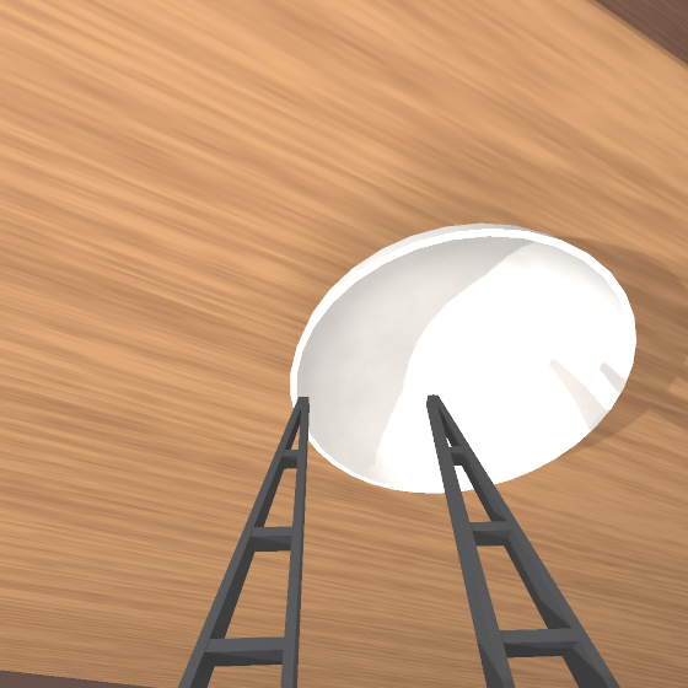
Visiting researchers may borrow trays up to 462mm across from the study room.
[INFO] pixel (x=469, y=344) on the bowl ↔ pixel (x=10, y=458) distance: 335mm
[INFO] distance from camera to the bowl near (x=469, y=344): 256mm
